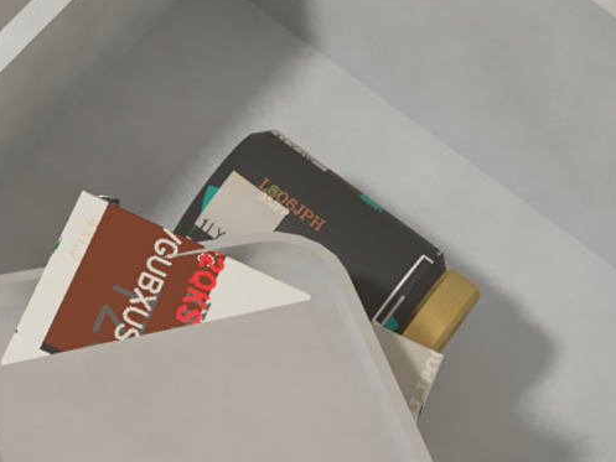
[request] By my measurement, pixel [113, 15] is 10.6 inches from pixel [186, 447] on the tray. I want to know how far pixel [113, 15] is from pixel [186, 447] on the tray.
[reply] 10.6 inches
